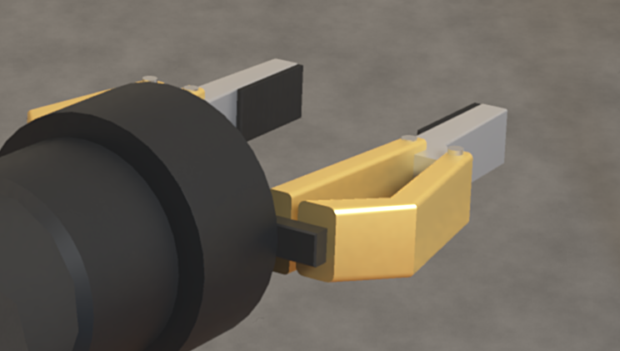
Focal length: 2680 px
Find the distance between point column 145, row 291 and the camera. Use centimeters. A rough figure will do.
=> 67
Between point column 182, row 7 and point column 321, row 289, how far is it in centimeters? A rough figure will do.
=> 49
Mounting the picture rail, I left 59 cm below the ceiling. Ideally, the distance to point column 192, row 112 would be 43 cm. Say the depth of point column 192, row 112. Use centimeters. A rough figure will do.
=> 70
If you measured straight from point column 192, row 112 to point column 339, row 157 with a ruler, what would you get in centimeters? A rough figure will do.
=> 174
